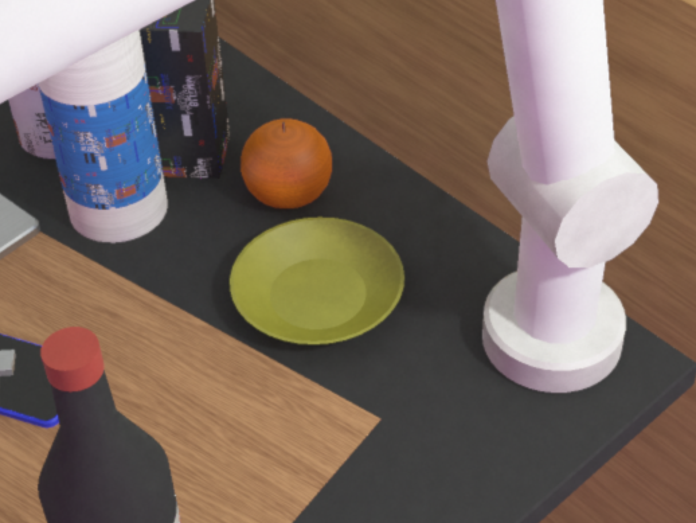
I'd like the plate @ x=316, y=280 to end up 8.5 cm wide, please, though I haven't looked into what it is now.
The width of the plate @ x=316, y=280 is 14.5 cm.
